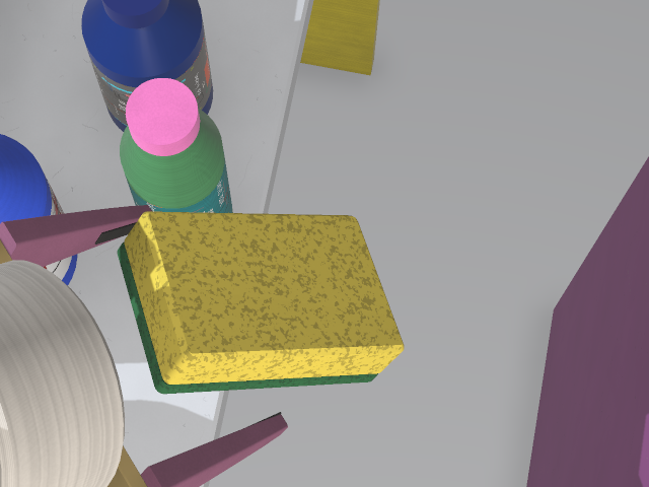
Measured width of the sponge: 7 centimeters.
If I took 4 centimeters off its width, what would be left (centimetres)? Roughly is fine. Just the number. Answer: 3
